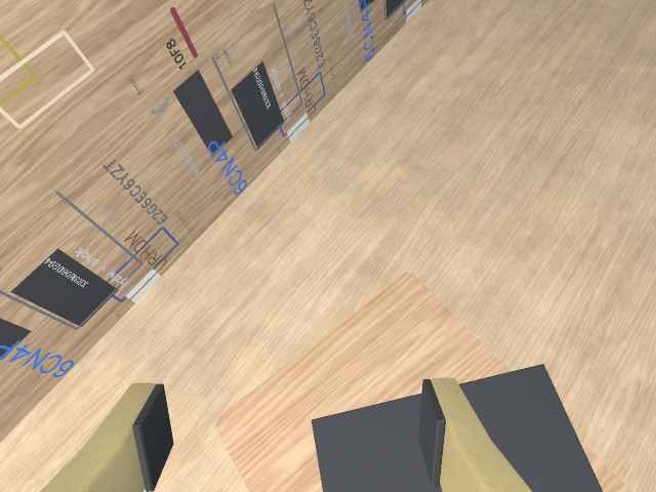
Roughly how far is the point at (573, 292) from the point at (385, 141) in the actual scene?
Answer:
0.31 m.
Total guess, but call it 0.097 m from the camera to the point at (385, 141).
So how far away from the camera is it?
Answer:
0.613 m.
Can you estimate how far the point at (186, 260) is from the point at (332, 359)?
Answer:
0.243 m.
